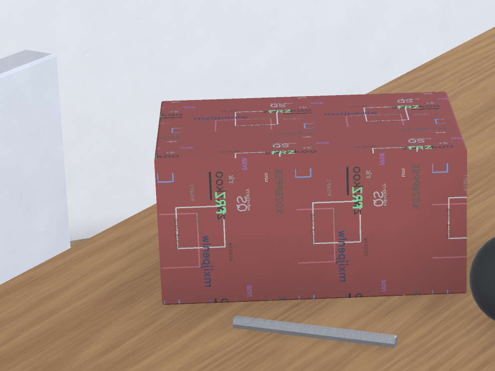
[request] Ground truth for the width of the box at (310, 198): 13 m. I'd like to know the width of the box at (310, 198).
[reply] 13 m can't be right. It looks like about 13.2 cm.
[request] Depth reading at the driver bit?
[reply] It's about 79.3 cm away.
